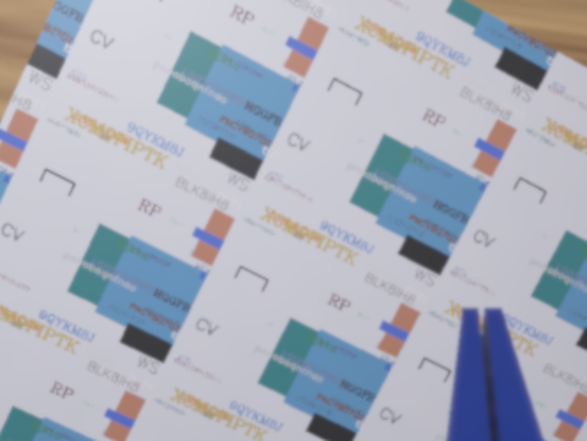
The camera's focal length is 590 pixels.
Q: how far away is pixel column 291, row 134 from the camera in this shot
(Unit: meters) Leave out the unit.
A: 0.174
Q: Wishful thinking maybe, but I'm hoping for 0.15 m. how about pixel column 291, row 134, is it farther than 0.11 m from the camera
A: Yes
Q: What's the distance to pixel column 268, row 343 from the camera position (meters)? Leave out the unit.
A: 0.179
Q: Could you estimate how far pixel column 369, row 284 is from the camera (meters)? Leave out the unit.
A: 0.172
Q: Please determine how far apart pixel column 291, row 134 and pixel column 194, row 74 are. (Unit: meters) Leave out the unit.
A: 0.031
